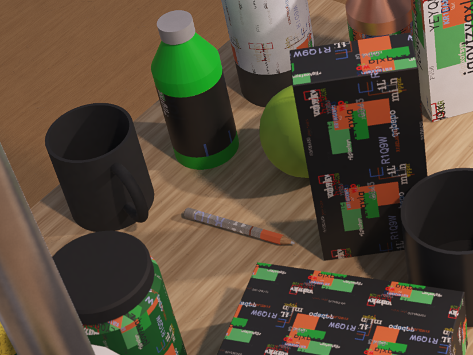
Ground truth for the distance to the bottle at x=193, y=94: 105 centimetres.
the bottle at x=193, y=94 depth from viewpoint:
105 centimetres.
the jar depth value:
85 centimetres.
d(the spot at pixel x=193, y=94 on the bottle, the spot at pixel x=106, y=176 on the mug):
10 centimetres.
